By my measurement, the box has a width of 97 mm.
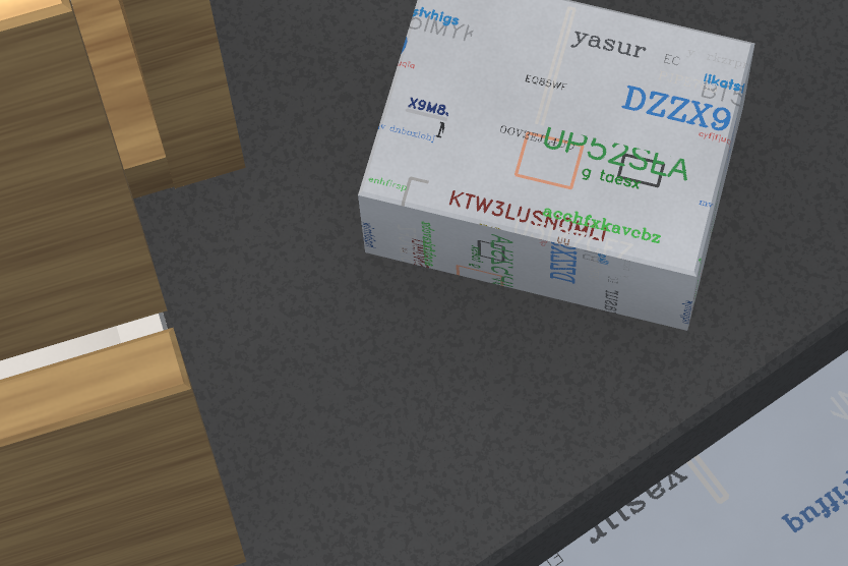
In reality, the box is 97 mm wide.
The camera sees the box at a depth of 783 mm.
